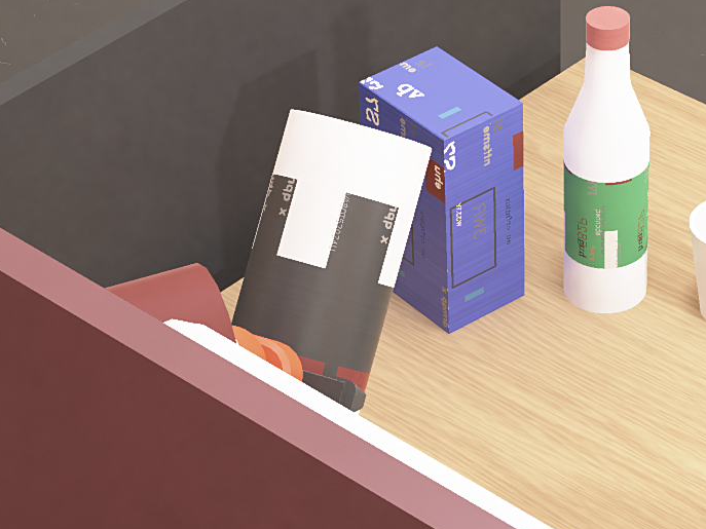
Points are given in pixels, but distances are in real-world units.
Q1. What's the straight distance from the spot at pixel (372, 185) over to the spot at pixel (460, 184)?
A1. 1.1 feet

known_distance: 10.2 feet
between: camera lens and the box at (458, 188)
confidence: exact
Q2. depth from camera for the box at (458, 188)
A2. 10.2 feet

